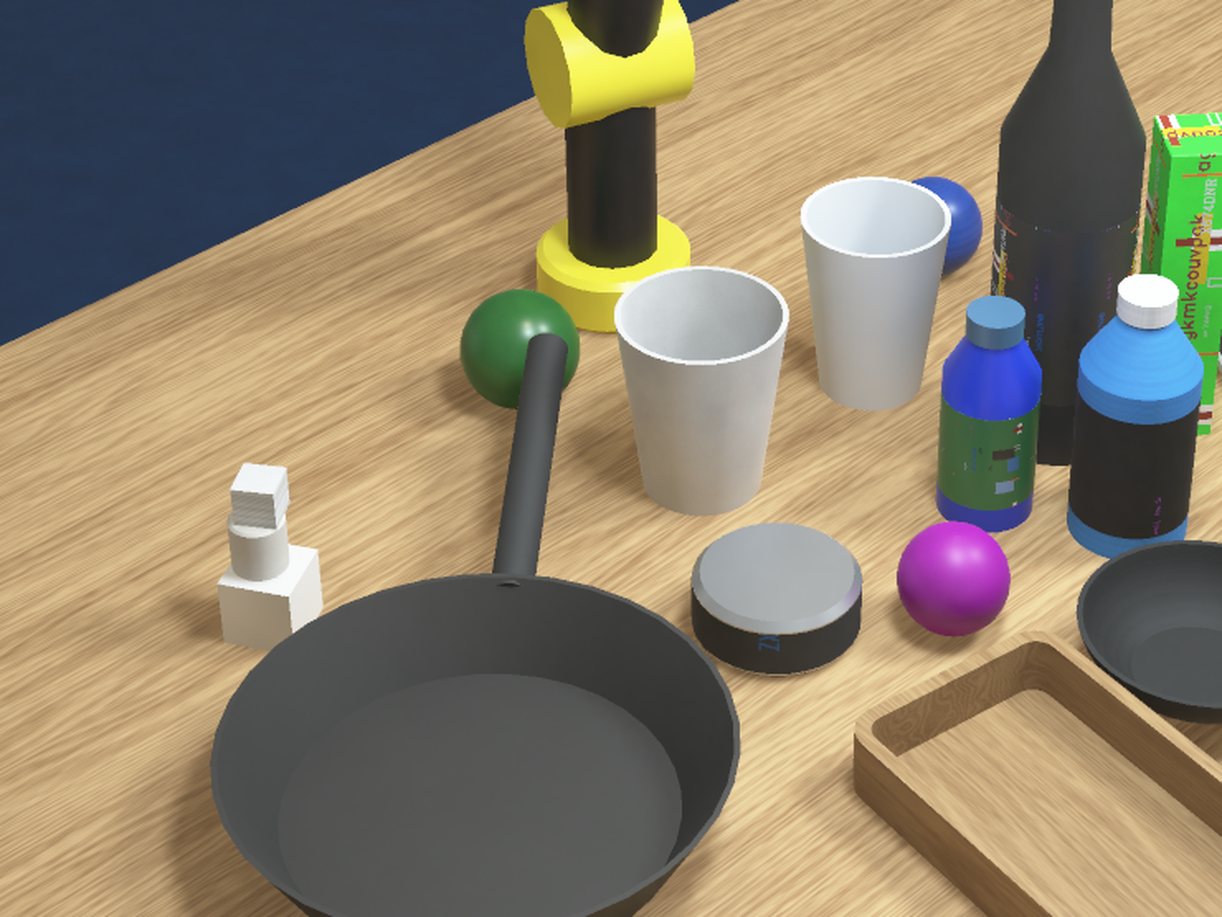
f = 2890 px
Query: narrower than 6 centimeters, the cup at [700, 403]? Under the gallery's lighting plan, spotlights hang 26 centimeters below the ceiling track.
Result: No
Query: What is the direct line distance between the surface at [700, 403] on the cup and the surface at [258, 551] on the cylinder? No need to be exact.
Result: Approximately 23 centimeters
